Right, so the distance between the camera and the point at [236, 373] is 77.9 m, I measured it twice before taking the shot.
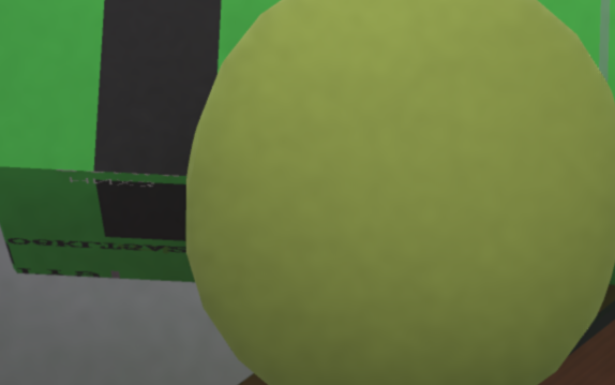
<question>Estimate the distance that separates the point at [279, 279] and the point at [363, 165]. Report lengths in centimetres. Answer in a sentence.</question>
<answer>I'd say 2.3cm.</answer>
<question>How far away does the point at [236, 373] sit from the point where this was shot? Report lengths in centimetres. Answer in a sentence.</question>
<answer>That 77.9 m doesn't fit this picture. I'd estimate 77.9cm.</answer>
